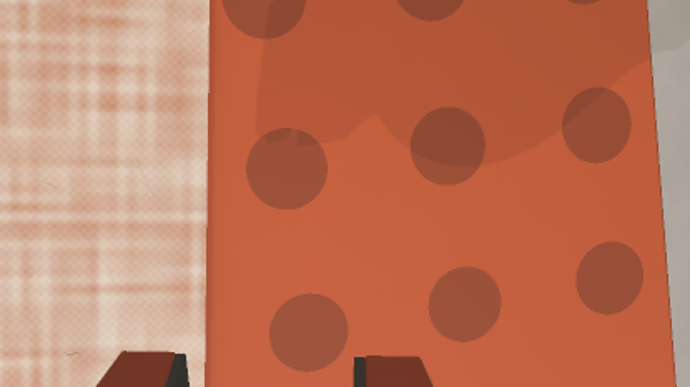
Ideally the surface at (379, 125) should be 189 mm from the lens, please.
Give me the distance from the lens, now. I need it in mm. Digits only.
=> 168
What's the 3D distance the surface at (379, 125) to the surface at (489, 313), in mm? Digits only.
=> 59
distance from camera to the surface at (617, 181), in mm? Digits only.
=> 184
